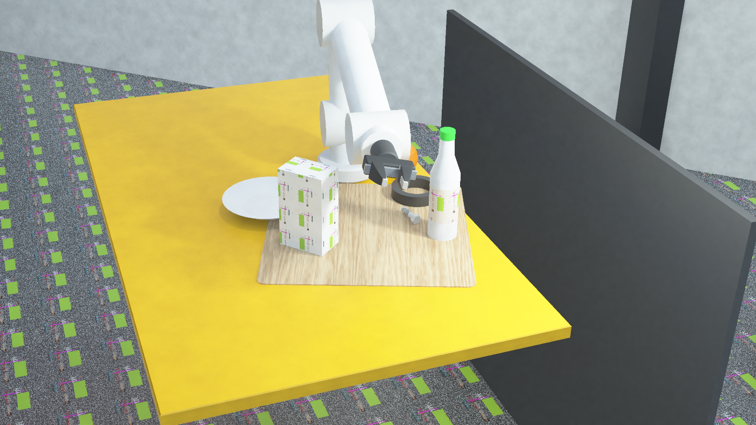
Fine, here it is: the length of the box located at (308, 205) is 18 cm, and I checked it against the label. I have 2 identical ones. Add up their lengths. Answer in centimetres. 36 cm
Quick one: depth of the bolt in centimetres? about 205 cm
